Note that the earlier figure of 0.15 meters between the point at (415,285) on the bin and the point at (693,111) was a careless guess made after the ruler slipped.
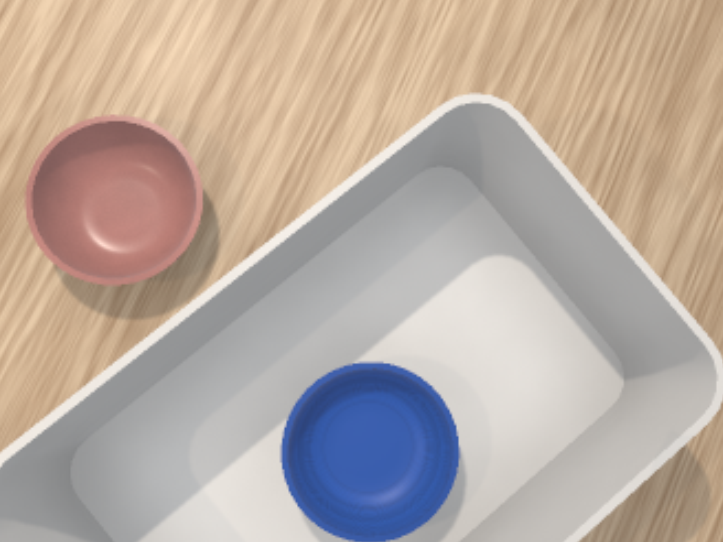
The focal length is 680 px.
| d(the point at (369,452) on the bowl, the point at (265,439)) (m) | 0.05 |
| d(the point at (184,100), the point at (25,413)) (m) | 0.17 |
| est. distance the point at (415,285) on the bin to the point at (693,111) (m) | 0.18 |
